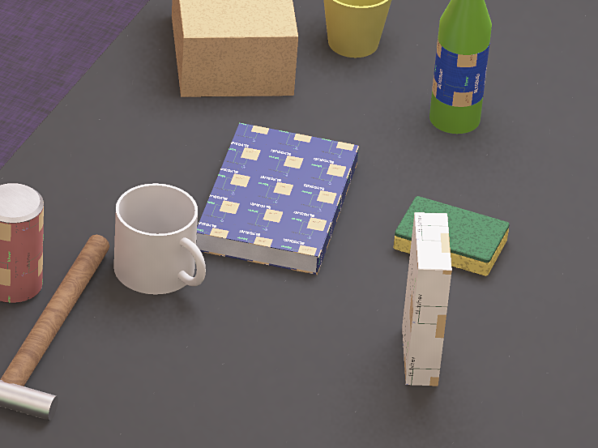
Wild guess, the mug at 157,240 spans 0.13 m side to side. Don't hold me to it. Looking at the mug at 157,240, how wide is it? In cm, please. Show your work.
Depth ≈ 374.2 cm
Endpoints: (115, 238), (195, 238)
Size in the image = 195 - 115 = 80 px
Focal length ≈ 3430 px
True size = depth × size in the image / focal length = 374.2 × 80 / 3430 = 8.7 cm
